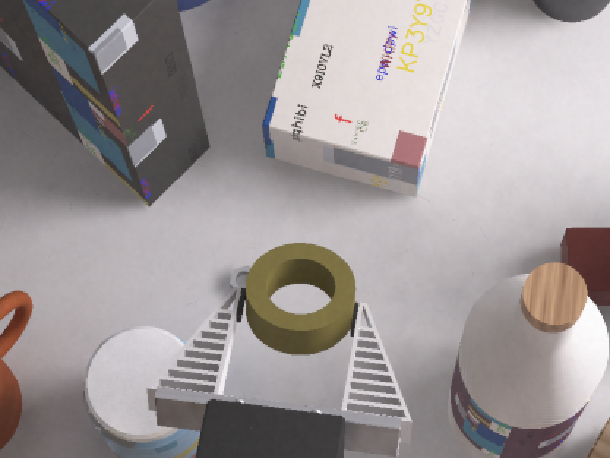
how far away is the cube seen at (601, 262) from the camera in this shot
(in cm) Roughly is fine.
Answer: Somewhere near 126 cm.
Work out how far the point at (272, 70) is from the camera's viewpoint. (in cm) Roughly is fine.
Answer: Roughly 134 cm.
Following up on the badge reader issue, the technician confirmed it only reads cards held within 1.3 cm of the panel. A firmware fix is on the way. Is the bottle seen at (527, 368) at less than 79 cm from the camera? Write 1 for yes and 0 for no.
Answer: 0
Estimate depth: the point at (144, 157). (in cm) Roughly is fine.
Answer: 123 cm from the camera.
